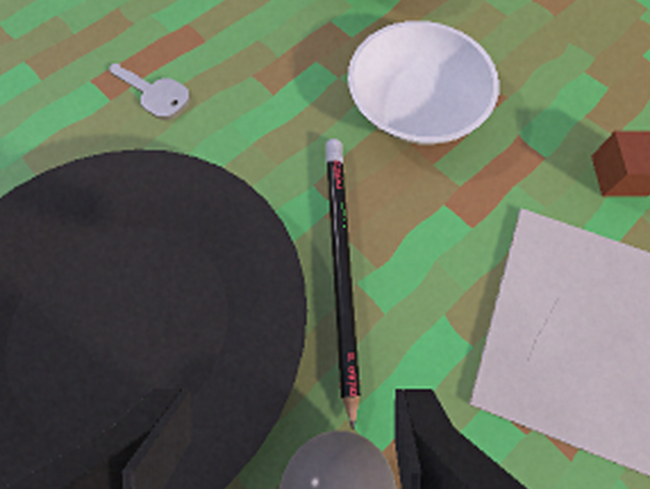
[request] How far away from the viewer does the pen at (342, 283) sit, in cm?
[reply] Roughly 22 cm
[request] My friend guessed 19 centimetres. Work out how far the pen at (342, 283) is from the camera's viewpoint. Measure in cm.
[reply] Roughly 22 cm
